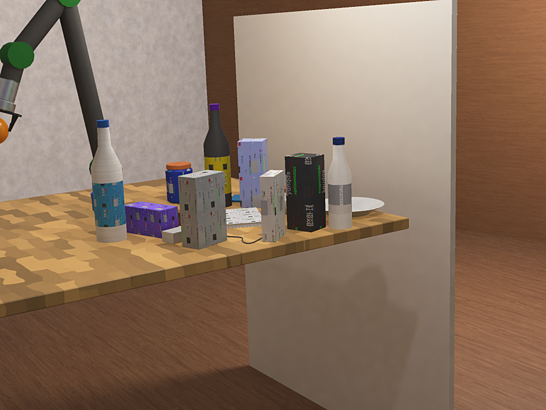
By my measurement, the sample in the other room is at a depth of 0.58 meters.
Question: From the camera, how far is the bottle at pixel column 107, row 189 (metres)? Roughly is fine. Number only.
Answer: 2

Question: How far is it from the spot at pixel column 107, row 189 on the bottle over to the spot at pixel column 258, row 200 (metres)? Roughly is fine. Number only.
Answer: 0.5

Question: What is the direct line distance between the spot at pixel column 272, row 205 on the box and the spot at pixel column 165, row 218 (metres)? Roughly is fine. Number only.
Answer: 0.3

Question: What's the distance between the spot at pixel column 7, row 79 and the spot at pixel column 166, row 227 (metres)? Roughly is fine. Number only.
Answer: 0.6

